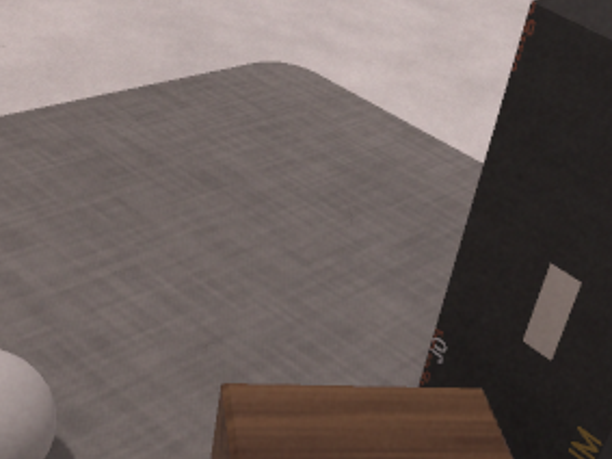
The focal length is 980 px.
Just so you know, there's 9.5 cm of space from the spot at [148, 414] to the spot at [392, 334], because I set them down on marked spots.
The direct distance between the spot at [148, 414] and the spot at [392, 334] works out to 9.5 cm.
